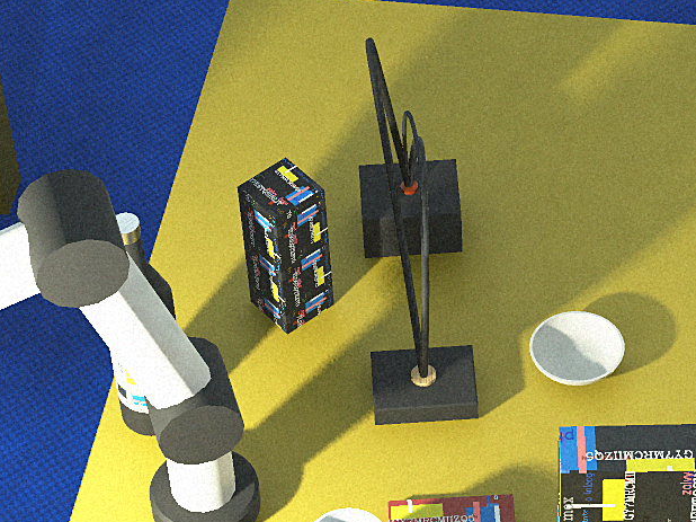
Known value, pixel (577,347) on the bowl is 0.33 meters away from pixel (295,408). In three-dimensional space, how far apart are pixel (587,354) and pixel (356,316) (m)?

About 0.27 meters.

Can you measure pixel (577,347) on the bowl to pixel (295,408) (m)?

0.33 meters.

